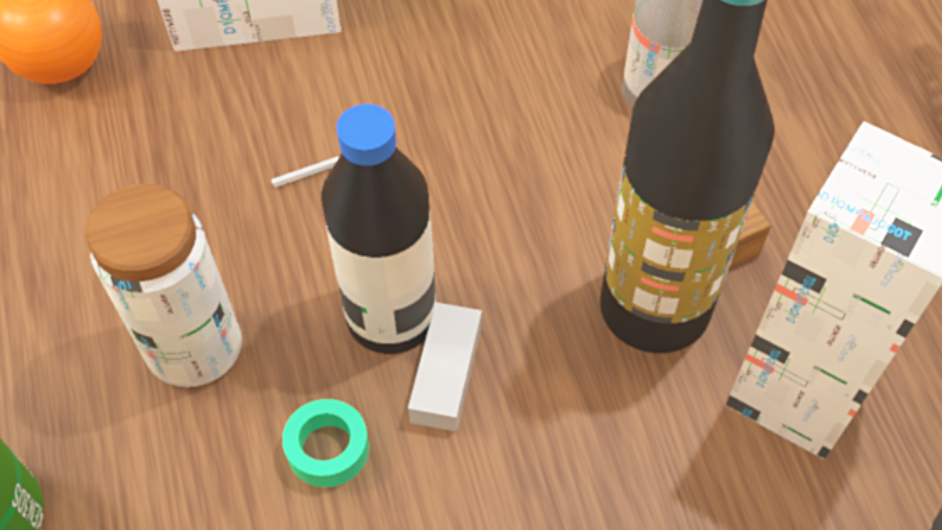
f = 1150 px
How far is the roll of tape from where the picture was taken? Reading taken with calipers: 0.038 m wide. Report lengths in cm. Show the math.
True span ≈ 3.8 cm, as given
Endpoints: (288, 455), (366, 429)
Apparent span = √((366 - 288)² + (455 - 429)²) = 82 px
Distance = focal length × true span / apparent span = 1150 × 3.8 / 82 = 53.3 cm
